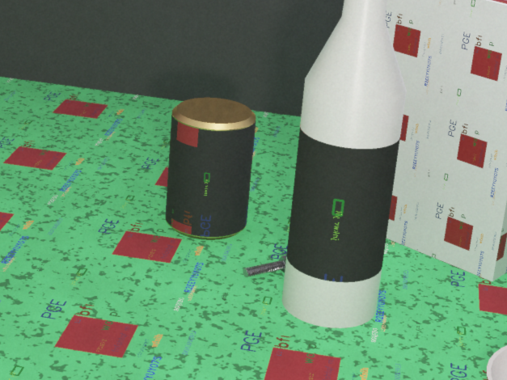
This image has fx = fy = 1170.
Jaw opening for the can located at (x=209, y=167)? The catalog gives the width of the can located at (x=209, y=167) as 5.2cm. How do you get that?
True size ≈ 5.2 cm, as given
There's nothing to calculate: the width is 5.2 cm.
